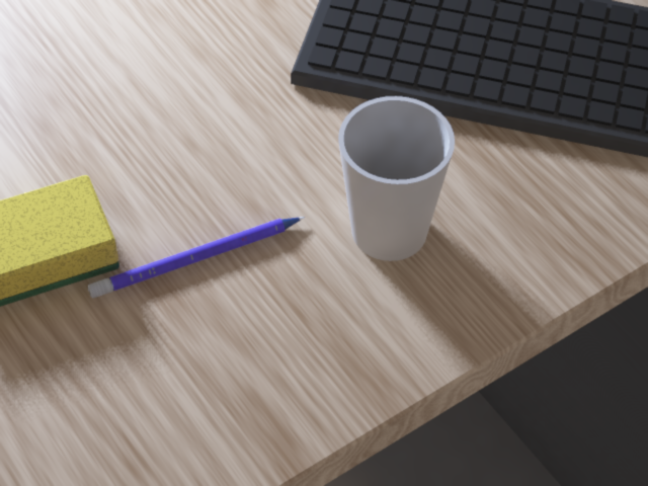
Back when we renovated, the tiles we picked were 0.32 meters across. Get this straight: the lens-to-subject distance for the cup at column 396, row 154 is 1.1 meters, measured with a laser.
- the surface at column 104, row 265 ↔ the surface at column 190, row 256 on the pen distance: 0.064 meters
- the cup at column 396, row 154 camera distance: 1.1 meters
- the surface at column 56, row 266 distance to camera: 1.066 meters
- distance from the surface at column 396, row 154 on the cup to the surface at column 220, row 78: 0.198 meters
